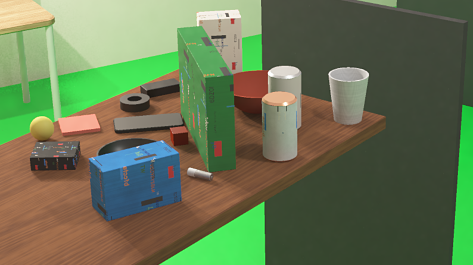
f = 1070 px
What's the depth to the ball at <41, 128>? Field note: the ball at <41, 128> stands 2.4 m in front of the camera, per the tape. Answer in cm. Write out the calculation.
Distance from the camera = 240.0 cm (your figure)
So the depth is 240.0 cm.
